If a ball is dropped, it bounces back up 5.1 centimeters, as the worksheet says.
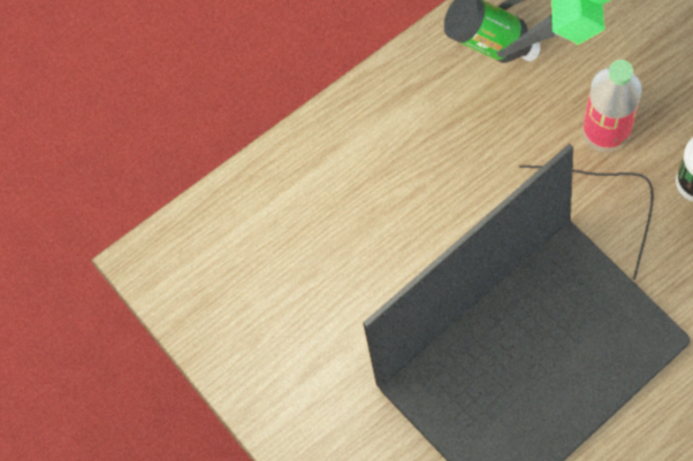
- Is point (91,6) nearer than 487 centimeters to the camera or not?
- Yes
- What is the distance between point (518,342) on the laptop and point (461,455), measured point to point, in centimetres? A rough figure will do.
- 17 centimeters
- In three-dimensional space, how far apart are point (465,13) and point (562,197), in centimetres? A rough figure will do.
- 28 centimeters
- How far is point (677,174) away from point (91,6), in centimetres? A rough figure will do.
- 153 centimeters
